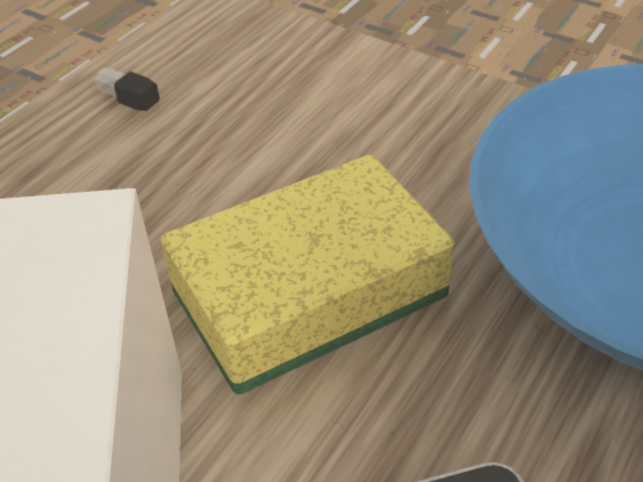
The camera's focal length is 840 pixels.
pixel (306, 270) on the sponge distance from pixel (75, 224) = 10 cm
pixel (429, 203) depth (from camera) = 38 cm
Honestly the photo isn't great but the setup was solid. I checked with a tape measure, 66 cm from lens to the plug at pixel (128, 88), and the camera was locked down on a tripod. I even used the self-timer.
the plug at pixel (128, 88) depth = 66 cm
